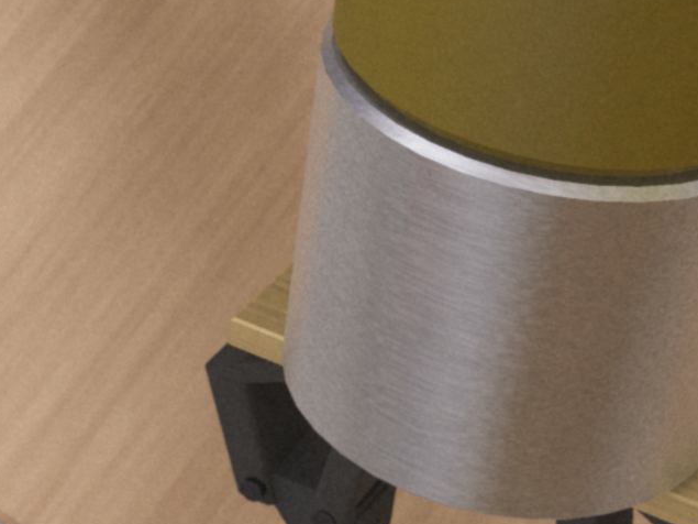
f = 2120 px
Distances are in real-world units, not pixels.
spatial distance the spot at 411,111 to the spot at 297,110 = 10 inches
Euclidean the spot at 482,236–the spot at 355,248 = 1 inch
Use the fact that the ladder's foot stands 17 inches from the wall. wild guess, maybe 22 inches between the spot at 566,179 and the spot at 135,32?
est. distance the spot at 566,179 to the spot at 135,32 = 12 inches
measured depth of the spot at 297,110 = 22 inches
